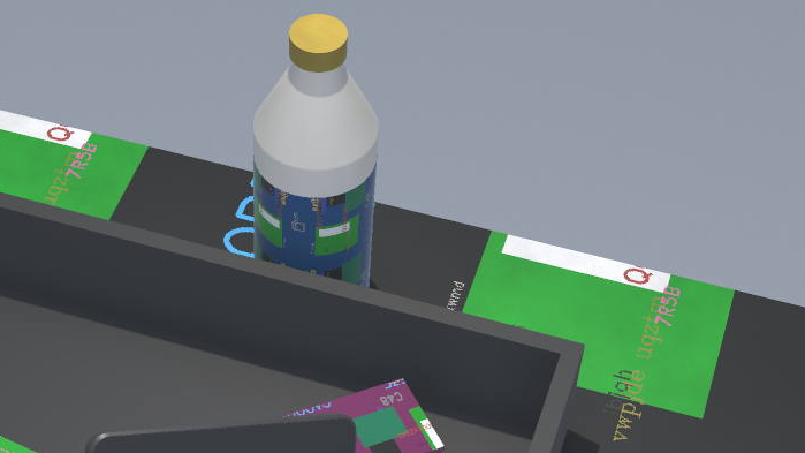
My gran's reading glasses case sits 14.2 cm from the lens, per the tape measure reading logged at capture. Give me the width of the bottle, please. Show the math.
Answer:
Depth ≈ 100.7 cm
Endpoints: (253, 145), (376, 152)
Size in the image = √((376 - 253)² + (152 - 145)²) = 123 px
Focal length ≈ 1900 px
Physical size = depth · size in the image / focal length = 100.7 · 123 / 1900 = 6.5 cm
